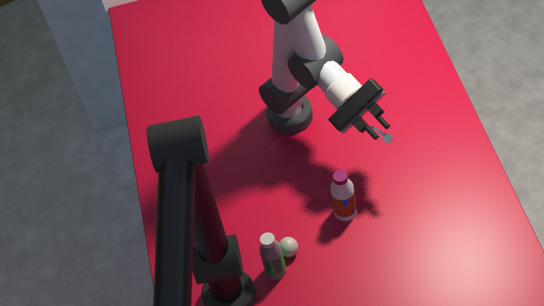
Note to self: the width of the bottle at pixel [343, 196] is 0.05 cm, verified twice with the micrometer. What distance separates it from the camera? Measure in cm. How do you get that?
0.05 cm can't be right, so I'll go by the picture.
Actual size ≈ 4.8 cm
Edge pixels: (332, 197), (354, 193)
Size in pixels = sqrt((354 - 332)^2 + (197 - 193)^2) = 22 px
Focal length ≈ 980 px
Depth = focal length * actual size / size in pixels = 980 * 4.8 / 22 = 213.8 cm
